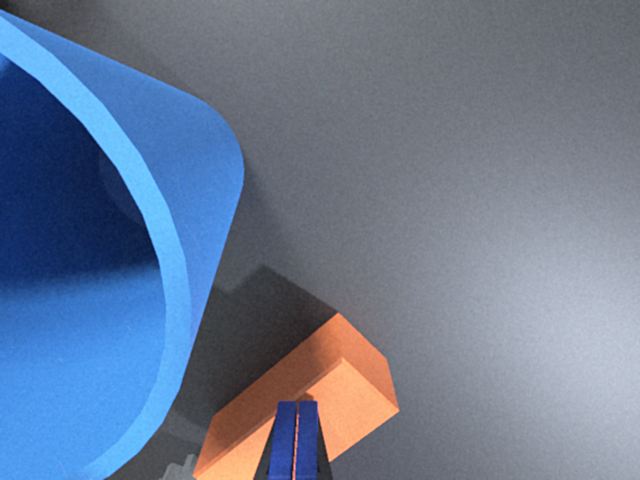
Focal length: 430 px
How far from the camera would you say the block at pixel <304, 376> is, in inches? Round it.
5 inches
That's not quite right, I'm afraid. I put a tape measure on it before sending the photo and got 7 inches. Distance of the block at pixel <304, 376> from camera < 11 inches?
yes
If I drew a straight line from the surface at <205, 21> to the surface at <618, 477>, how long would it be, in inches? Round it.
12 inches
